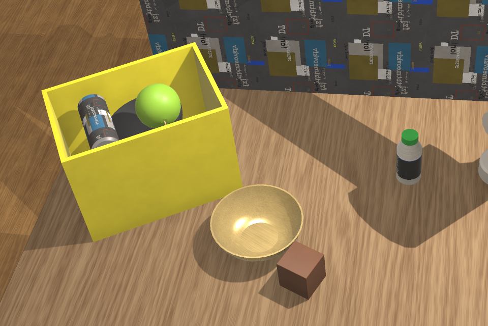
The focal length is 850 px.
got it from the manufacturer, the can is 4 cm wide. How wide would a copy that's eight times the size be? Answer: That would be 32 cm.
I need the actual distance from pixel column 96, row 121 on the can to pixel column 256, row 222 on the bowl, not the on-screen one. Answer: It comes to 27 cm.
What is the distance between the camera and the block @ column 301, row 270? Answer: Depth: 110 cm.
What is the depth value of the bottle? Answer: 120 cm from the camera.
